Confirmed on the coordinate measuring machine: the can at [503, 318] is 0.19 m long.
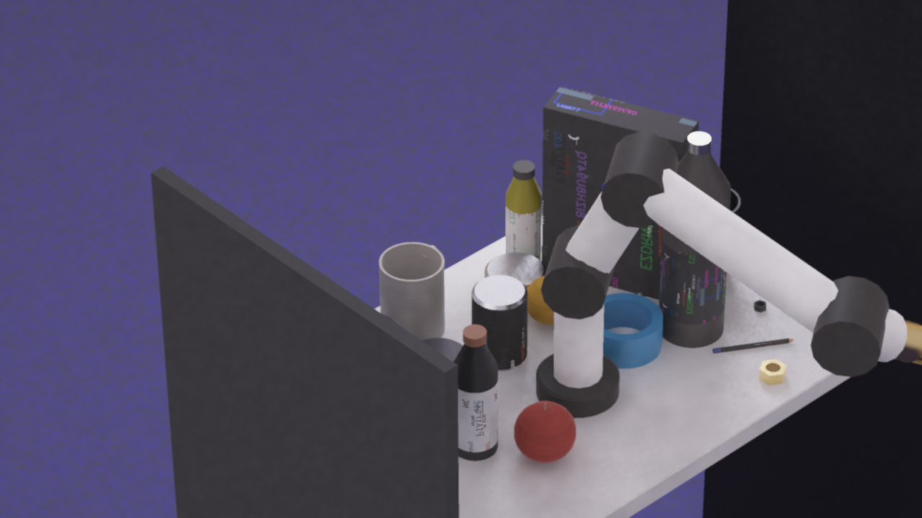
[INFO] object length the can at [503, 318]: 0.19 m.
